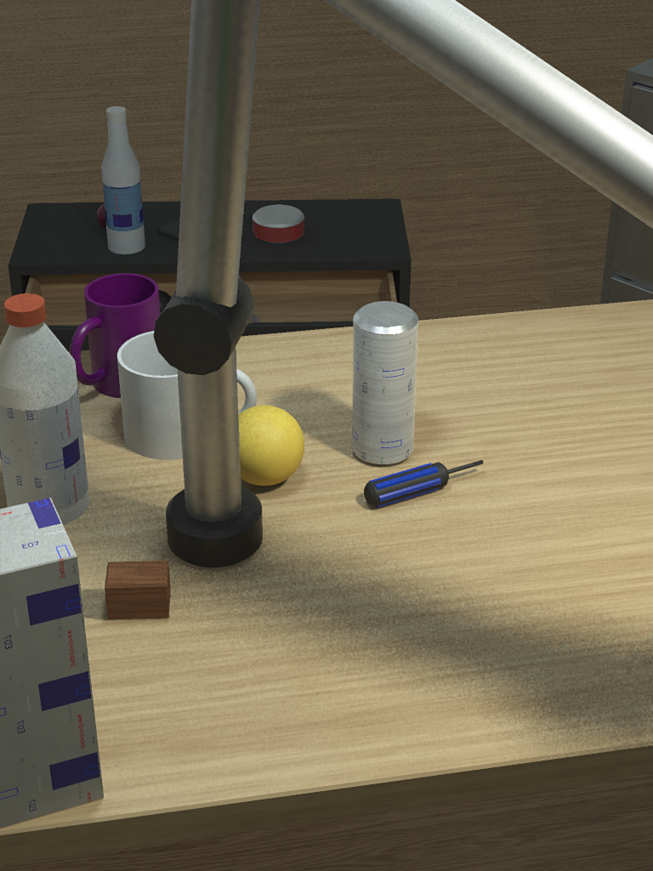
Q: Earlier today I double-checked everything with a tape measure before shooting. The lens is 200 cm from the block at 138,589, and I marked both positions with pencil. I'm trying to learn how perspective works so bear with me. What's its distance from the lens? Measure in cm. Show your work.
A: Distance ≈ 200.0 cm (as stated)
So the depth is 200.0 cm.
